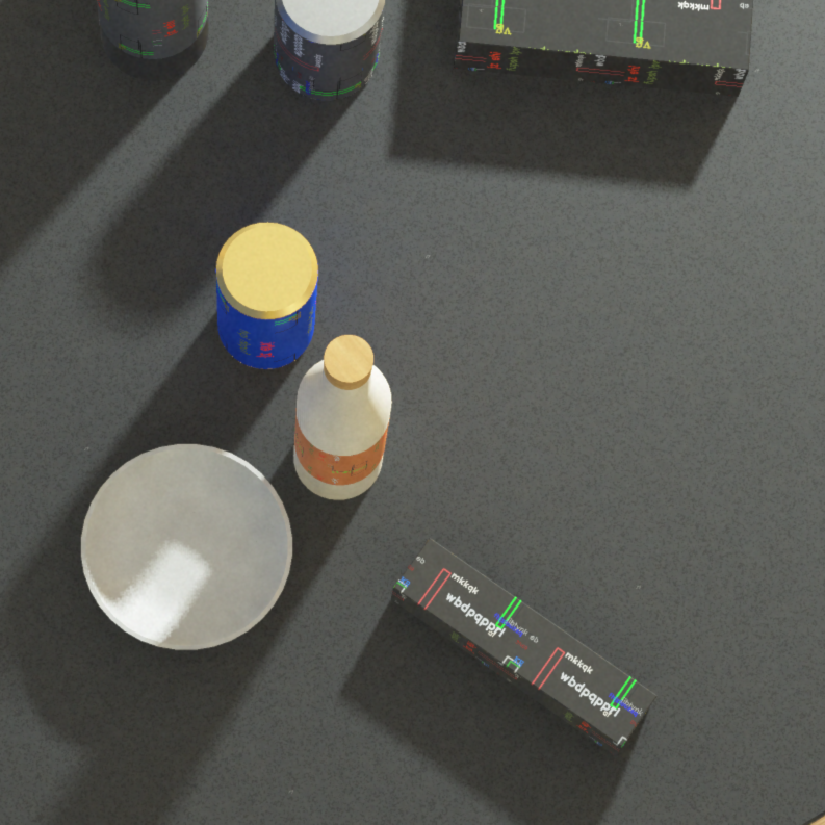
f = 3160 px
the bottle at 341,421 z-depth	2 metres
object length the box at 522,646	0.2 metres
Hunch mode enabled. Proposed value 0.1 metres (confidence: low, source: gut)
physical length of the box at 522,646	0.2 metres
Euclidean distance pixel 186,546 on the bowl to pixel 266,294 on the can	0.2 metres
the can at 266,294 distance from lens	2 metres
